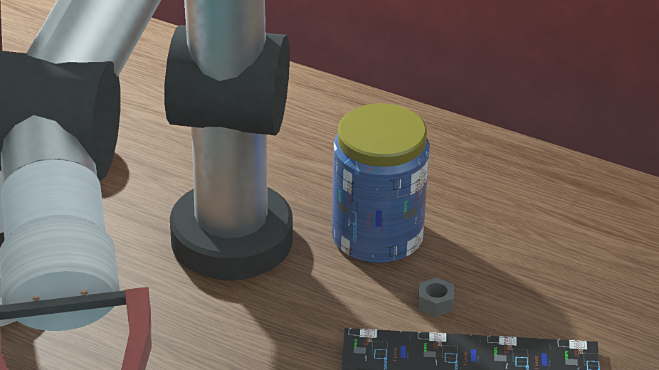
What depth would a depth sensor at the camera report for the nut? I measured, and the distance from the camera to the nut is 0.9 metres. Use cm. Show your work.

Depth = 90.0 cm (given)
No estimate is needed, so the answer is 90.0 cm.
